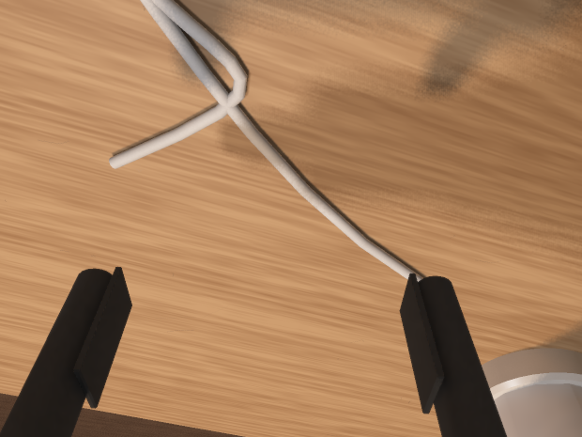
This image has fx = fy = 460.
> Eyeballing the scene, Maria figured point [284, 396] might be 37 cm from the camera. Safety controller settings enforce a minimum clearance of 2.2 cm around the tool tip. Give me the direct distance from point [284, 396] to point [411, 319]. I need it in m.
0.246 m
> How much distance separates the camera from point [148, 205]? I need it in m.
0.227 m
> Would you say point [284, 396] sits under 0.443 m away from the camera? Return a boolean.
true
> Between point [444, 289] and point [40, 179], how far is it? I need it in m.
0.189 m
